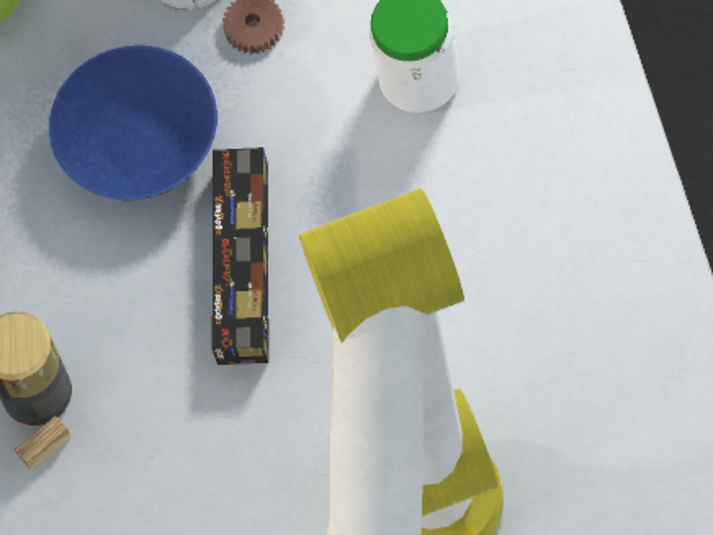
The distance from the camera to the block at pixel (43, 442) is 3.51 m.
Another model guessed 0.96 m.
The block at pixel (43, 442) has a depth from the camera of 3.51 m.
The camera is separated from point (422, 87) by 3.58 m.
